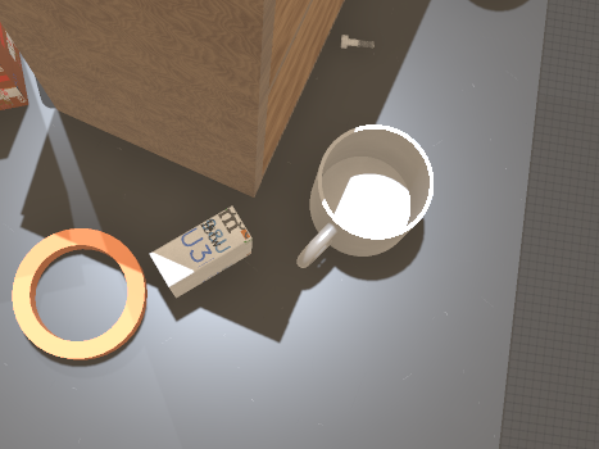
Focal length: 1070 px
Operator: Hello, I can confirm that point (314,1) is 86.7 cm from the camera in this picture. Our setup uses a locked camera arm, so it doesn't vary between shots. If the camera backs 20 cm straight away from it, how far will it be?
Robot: 106.7 cm
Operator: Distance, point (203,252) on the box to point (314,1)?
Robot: about 24.1 cm
